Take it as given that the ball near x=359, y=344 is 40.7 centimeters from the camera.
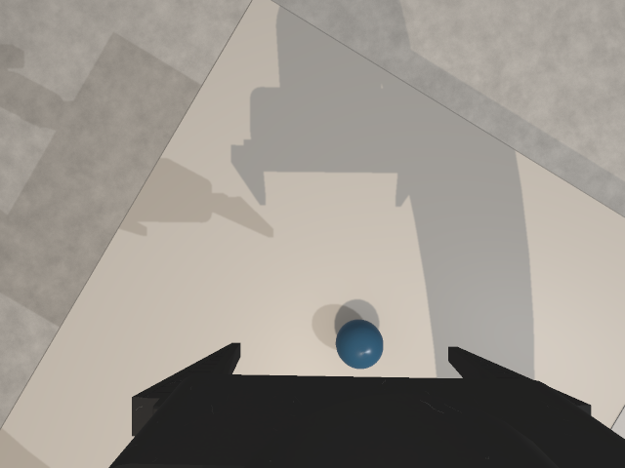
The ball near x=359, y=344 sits 40.7 centimeters from the camera.
